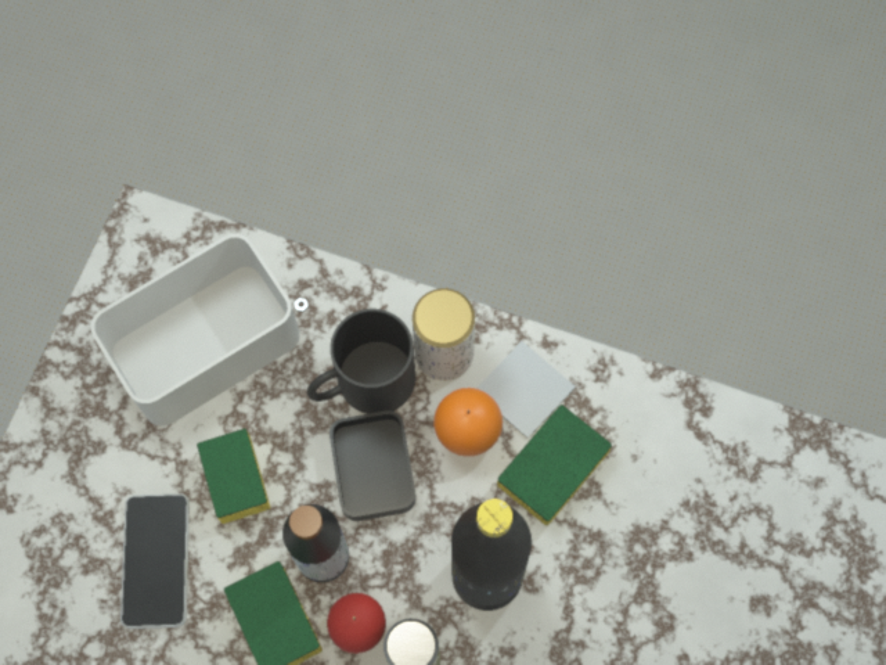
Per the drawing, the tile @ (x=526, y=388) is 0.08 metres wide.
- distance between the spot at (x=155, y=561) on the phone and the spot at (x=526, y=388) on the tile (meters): 0.45
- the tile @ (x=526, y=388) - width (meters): 0.08
